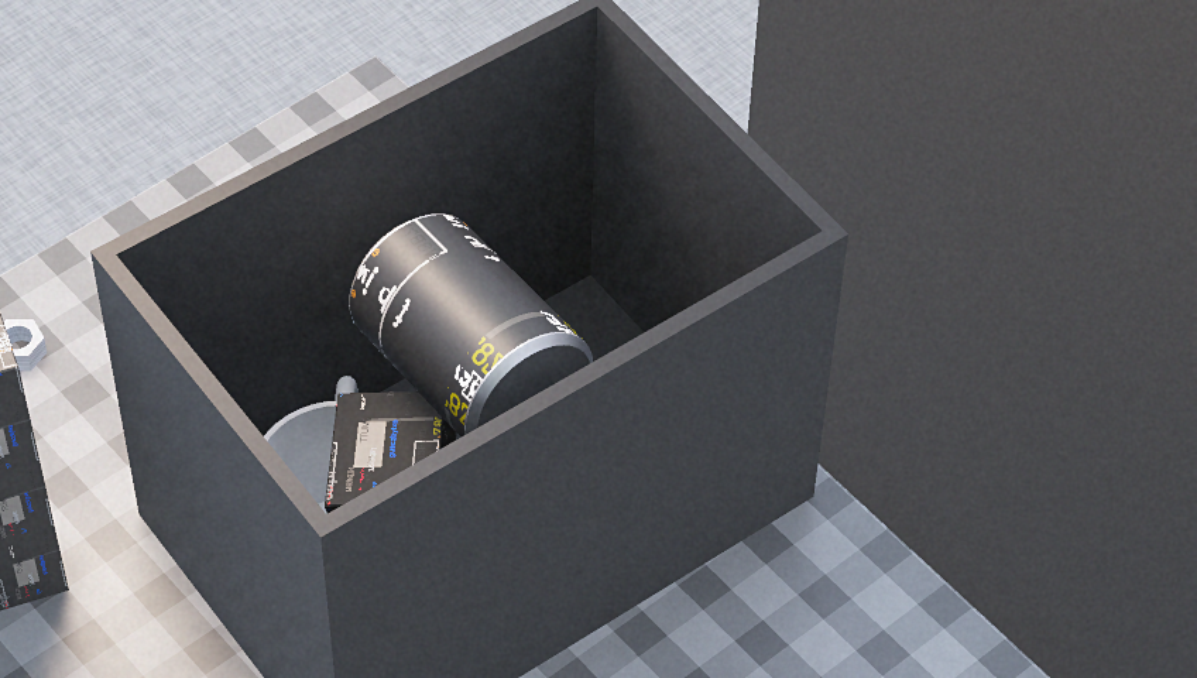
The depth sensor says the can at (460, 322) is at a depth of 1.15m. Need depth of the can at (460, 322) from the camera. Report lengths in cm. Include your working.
Depth ≈ 115.0 cm (from the question)
Answer: 115.0 cm
